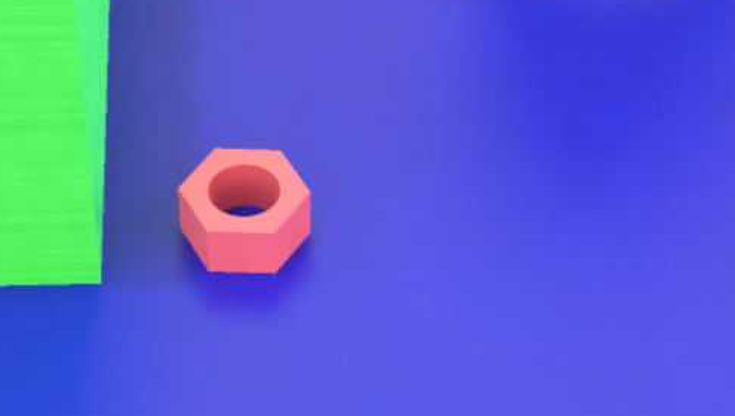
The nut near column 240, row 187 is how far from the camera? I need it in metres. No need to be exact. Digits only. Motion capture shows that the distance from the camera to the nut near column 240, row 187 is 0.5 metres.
0.5
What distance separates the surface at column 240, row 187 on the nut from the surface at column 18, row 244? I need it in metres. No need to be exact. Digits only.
0.04
